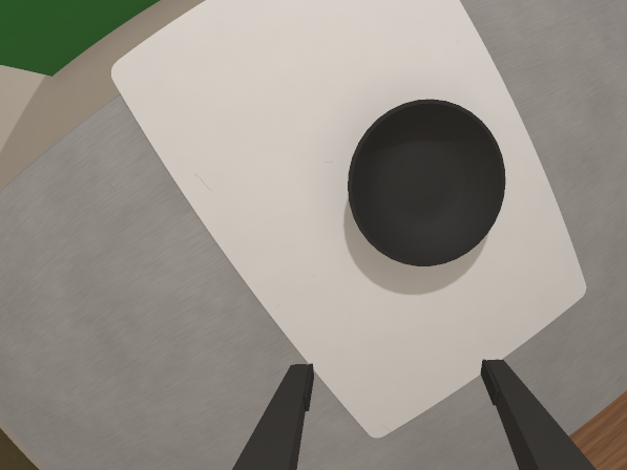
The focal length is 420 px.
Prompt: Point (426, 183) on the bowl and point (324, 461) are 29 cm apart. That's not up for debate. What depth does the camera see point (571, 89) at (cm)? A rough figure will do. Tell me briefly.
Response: 32 cm.

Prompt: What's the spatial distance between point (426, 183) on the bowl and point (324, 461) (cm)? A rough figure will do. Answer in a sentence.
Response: I get 29 cm.

